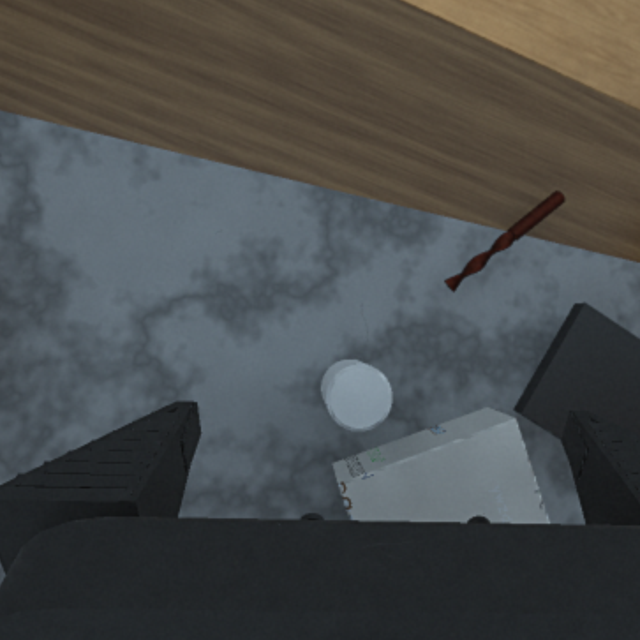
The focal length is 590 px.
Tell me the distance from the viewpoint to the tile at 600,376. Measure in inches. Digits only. 9.2
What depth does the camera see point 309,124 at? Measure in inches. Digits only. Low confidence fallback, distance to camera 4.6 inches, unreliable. 9.6
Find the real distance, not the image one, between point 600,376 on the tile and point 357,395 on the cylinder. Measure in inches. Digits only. 4.3
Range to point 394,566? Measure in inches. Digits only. 4.2
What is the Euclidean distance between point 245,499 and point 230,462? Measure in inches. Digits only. 0.6
